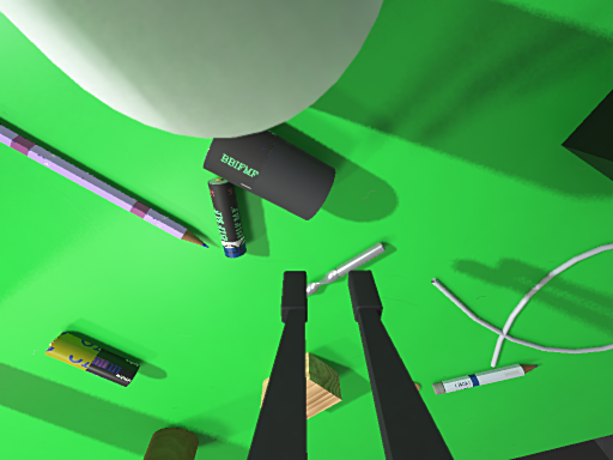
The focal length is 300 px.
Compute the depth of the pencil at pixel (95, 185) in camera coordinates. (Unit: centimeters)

around 16.9 centimetres

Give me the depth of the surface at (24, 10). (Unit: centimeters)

around 2.6 centimetres

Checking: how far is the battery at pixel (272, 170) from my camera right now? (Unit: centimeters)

around 14.3 centimetres

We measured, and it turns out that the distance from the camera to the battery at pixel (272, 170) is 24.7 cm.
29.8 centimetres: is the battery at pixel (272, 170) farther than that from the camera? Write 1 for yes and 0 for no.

0

